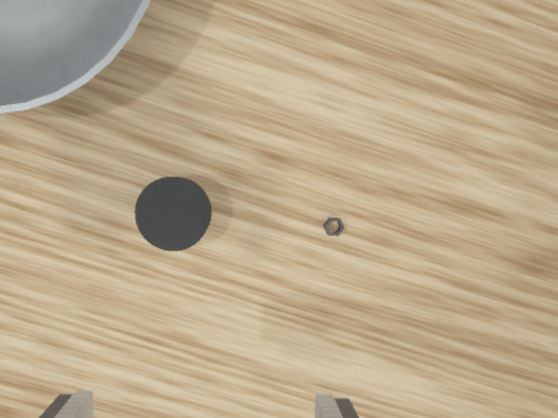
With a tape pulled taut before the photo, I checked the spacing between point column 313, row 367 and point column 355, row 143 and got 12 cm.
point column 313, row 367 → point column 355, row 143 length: 12 cm
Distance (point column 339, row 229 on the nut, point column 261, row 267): 4.4 cm
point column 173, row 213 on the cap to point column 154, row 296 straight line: 5 cm
